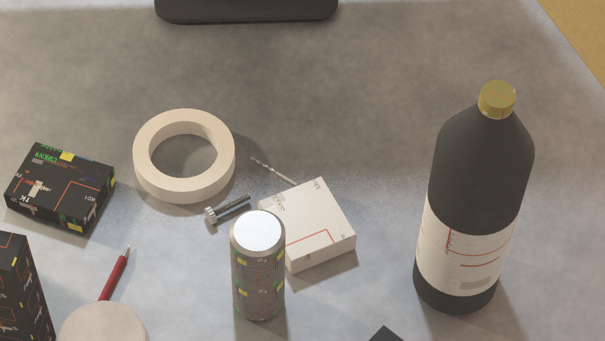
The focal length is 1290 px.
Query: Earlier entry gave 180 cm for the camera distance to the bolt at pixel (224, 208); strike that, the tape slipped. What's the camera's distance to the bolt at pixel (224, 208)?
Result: Around 136.9 cm.
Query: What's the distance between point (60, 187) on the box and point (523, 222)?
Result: I get 49.4 cm.
